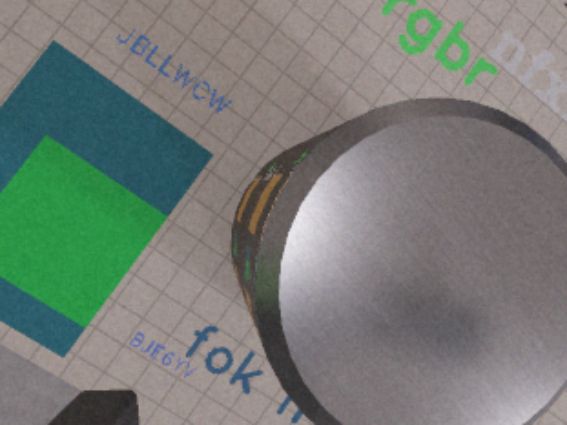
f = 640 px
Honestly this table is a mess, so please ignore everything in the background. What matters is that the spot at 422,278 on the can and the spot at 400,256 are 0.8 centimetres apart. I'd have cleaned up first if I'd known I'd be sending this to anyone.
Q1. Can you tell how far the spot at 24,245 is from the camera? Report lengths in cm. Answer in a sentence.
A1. That's 28.1cm.

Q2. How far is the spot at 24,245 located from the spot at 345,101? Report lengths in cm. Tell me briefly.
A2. Straight line: 15.1cm.

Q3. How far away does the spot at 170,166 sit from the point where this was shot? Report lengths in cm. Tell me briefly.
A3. 28.7cm.

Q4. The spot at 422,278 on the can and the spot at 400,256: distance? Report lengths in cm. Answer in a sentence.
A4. You said it's 0.8cm.

